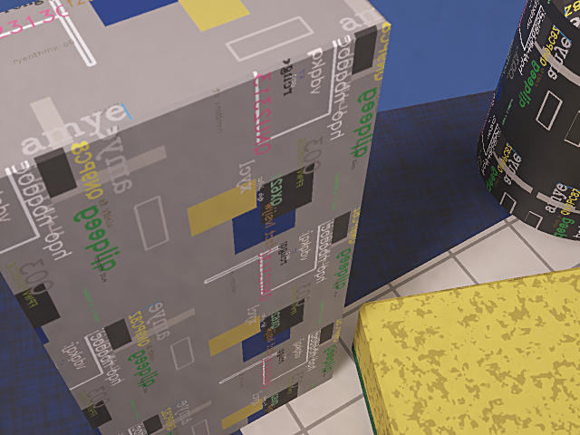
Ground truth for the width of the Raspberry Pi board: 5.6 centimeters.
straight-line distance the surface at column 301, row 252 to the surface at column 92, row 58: 8.3 centimeters
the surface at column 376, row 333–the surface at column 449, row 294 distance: 3.3 centimeters
